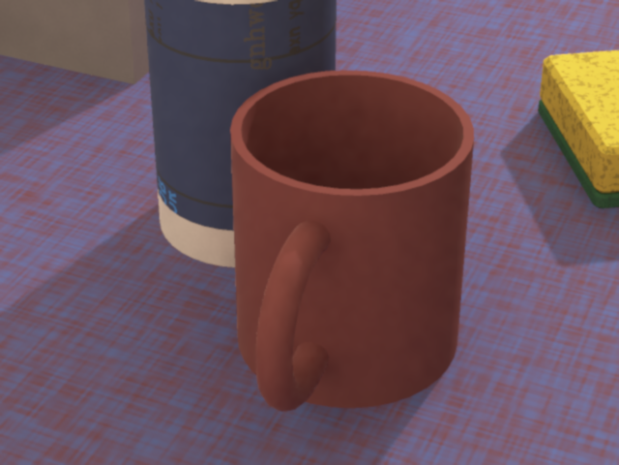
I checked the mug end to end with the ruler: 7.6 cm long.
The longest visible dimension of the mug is 7.6 cm.
